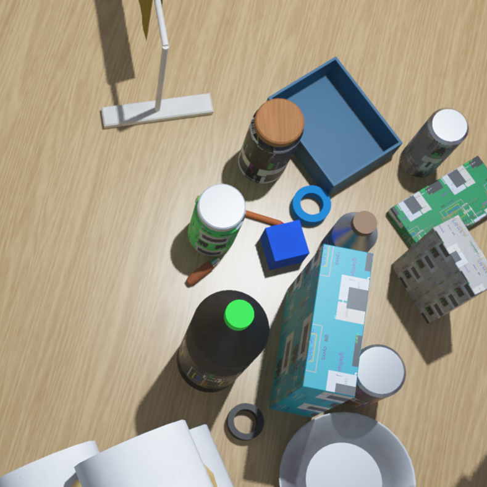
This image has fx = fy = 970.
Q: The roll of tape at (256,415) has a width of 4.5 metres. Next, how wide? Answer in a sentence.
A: It looks closer to 0.05 metres, so I'd double-check that 4.5 metres.
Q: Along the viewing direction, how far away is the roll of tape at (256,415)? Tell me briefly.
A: Approximately 1.28 metres.
